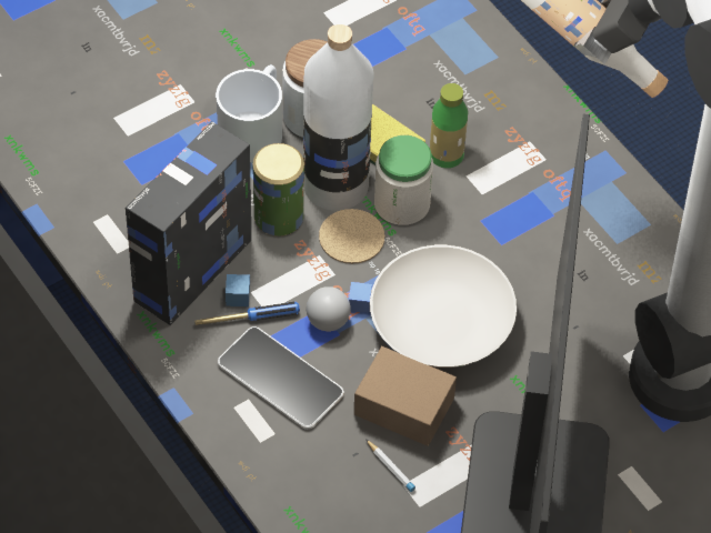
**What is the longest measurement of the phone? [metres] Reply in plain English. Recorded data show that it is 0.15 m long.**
I'll go with the given 0.15 m.

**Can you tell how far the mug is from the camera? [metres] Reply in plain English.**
The depth is 3.26 m.

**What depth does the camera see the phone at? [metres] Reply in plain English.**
3.02 m.

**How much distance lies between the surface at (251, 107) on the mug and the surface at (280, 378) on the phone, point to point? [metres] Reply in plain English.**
Straight line: 0.42 m.

